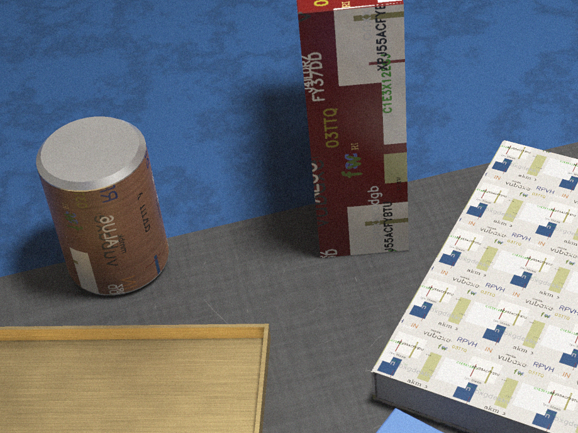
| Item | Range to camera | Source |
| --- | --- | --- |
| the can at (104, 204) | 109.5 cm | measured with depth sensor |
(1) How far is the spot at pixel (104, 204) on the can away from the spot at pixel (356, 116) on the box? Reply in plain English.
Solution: Straight line: 23.8 cm.
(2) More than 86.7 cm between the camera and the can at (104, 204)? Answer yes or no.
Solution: yes
